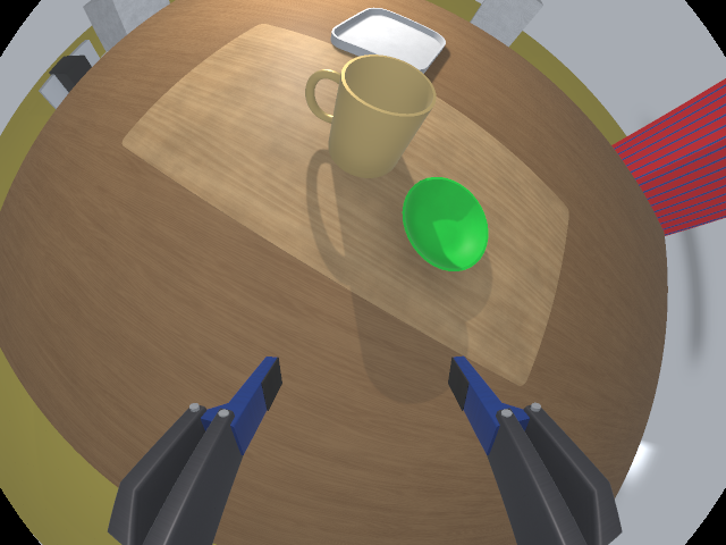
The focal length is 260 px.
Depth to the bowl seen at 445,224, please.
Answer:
Maybe 28.6 cm.
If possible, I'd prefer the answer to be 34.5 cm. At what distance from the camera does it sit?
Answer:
About 28.6 cm.
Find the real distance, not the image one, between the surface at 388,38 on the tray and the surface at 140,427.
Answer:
That's roughly 67.4 cm.
